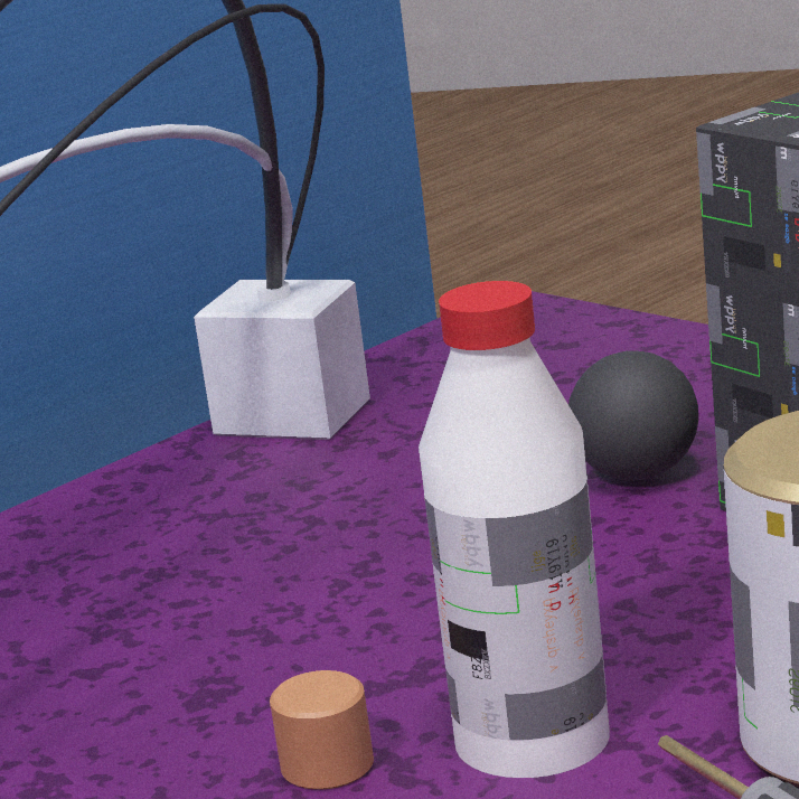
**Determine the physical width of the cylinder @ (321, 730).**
33 mm

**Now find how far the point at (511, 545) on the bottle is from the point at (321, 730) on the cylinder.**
96 mm

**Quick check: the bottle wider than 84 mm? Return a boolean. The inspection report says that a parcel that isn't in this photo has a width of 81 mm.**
false

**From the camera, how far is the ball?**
929 mm

